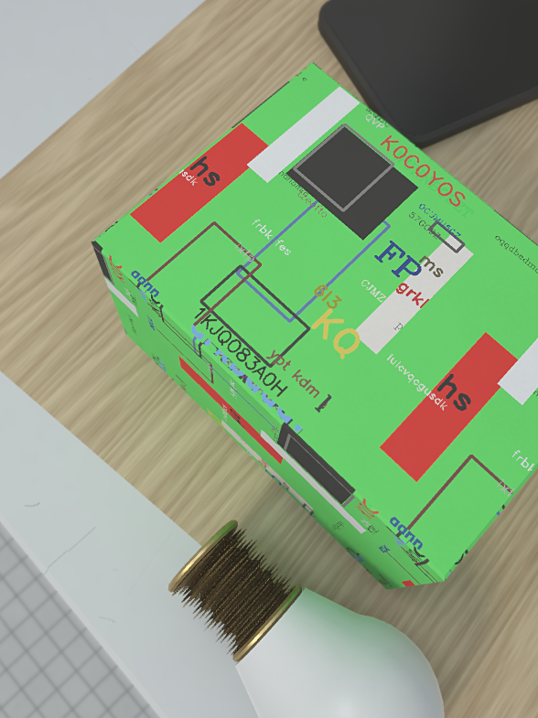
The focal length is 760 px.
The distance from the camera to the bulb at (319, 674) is 18 cm.
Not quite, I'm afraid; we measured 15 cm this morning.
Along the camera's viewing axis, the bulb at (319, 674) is 15 cm out.
